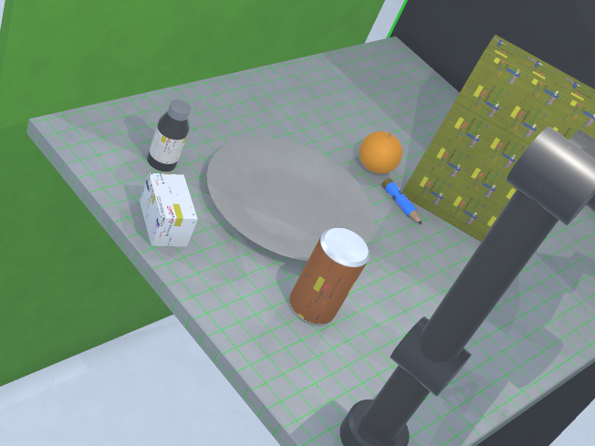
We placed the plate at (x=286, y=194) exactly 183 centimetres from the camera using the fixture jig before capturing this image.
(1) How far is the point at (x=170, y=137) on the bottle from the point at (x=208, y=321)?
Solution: 36 centimetres
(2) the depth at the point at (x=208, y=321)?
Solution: 154 centimetres
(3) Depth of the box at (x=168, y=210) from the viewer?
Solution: 159 centimetres
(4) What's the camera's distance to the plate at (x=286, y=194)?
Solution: 183 centimetres
